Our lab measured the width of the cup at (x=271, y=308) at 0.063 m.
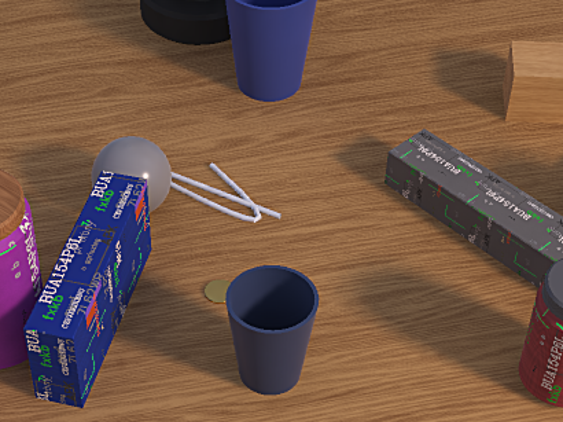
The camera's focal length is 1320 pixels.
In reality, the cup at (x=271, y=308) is 0.063 m wide.
